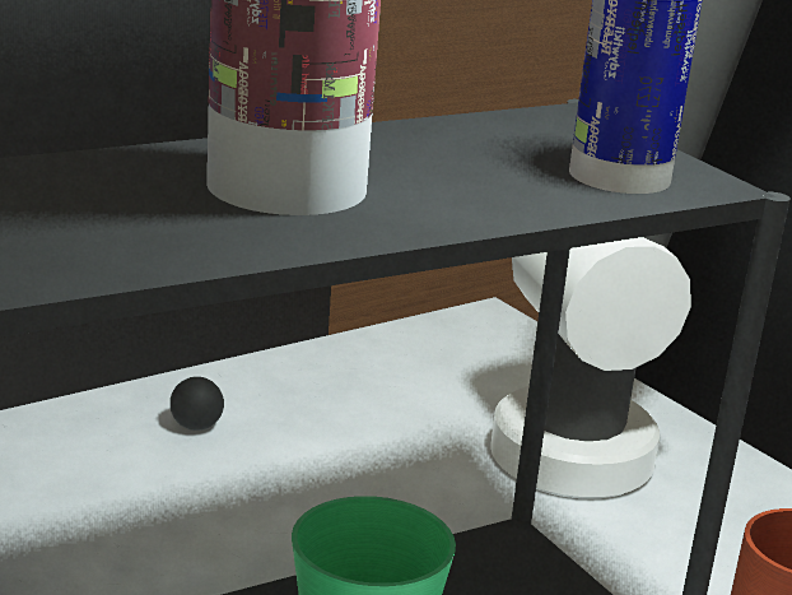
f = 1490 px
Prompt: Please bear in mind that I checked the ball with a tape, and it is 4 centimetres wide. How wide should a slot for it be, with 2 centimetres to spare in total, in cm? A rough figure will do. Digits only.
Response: 6

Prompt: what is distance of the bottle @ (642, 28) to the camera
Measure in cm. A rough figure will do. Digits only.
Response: 73

